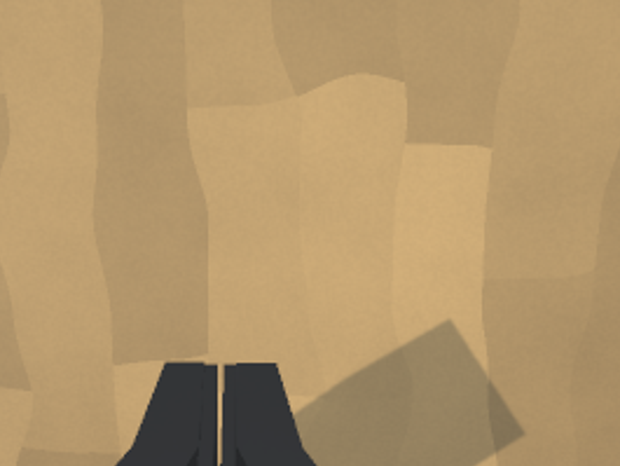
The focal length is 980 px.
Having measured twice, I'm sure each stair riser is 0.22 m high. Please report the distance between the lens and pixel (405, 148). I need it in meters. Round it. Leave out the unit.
0.17
